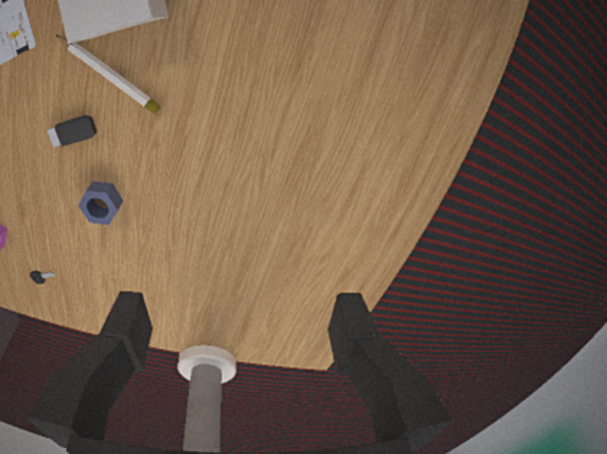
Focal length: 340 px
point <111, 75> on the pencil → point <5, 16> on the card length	0.135 m
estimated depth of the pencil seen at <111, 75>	0.234 m
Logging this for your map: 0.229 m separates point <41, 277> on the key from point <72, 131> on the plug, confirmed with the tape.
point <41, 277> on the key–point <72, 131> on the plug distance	0.229 m
